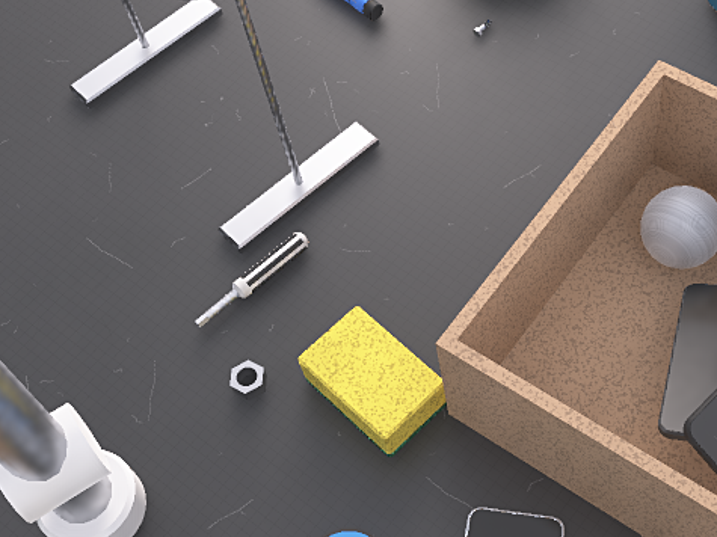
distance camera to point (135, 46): 112.6cm
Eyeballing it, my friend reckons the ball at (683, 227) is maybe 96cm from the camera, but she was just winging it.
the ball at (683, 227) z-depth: 87.6cm
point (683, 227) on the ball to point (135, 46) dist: 55.6cm
